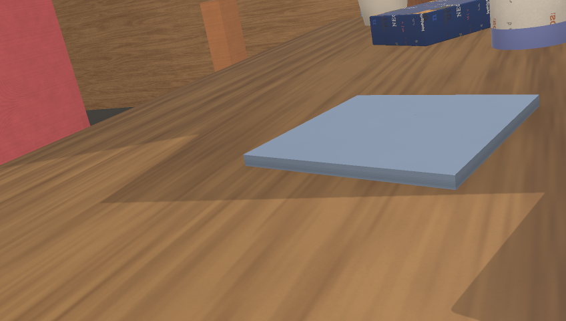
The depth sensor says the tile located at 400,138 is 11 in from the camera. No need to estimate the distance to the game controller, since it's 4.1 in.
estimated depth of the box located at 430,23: 22.4 in.
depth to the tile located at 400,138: 11 in.
